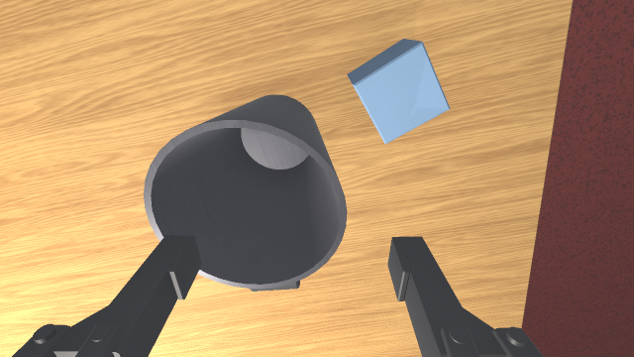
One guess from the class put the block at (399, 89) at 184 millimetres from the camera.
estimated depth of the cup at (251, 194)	199 millimetres
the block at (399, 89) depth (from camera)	166 millimetres
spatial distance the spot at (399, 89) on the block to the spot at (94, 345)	167 millimetres
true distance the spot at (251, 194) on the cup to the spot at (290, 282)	75 millimetres
